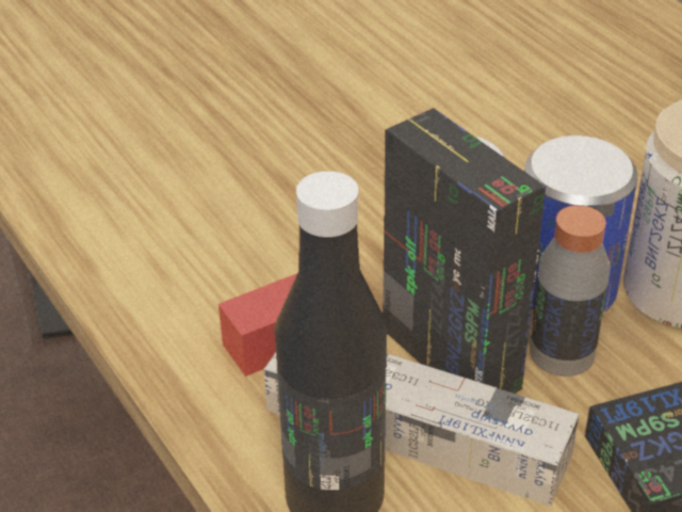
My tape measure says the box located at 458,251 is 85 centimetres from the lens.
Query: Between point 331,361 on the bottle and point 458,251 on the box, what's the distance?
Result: 15.2 centimetres
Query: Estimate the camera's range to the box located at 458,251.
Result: 85 centimetres
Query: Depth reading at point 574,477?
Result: 87.6 centimetres
